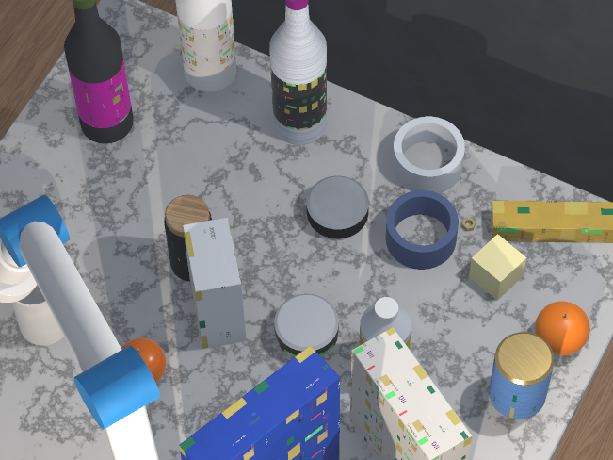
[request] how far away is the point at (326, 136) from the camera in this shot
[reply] The depth is 266 cm.
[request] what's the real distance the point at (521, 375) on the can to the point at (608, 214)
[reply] roughly 32 cm
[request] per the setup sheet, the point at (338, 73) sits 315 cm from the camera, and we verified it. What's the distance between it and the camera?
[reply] That's given as 315 cm.
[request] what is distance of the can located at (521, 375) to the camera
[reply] 239 cm from the camera.
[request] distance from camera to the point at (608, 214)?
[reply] That's 259 cm.
